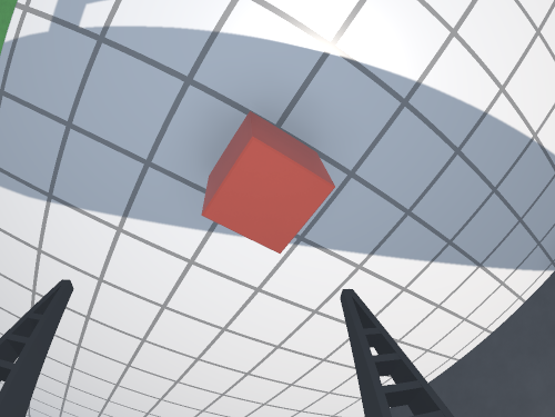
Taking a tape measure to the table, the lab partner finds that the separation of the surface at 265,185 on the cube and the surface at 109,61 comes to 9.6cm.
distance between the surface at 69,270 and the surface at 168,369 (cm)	12.9
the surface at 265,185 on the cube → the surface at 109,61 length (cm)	9.6
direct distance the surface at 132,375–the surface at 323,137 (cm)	26.7
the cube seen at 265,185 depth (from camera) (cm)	13.1
